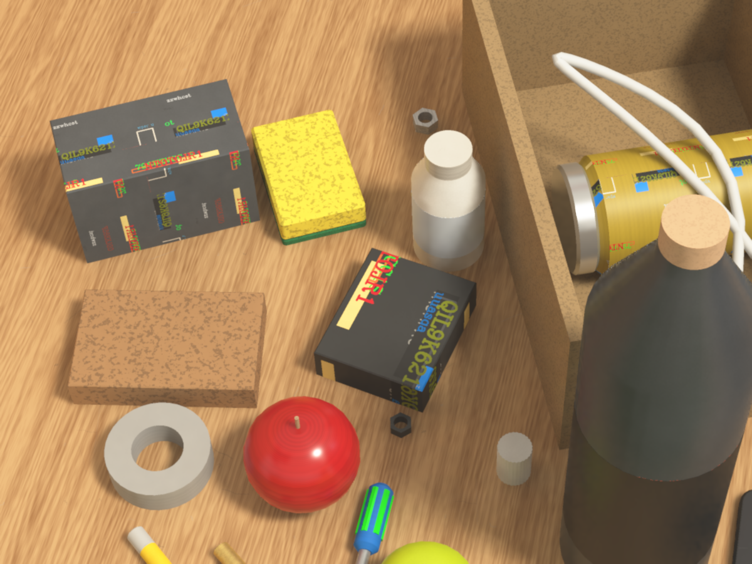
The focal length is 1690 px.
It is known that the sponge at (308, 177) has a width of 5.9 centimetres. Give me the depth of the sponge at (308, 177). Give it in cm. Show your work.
Real size: about 5.9 cm (as stated)
Opposite edges: (266, 189), (350, 164)
Size in the image = sqrt((350 - 266)^2 + (189 - 164)^2) = 88 px
Distance from the camera = focal length * real size / size in the image = 1690 * 5.9 / 88 = 113.3 cm
